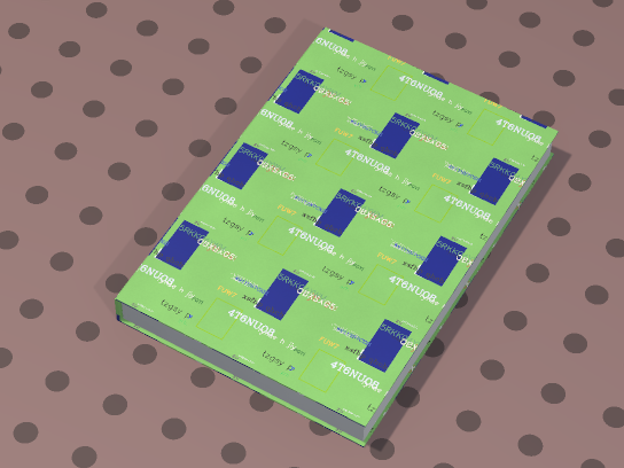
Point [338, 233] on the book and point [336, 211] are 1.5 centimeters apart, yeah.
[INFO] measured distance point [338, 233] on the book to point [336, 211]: 1.5 centimeters
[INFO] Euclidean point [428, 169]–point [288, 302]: 12.1 centimeters
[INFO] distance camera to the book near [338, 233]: 109.8 centimeters
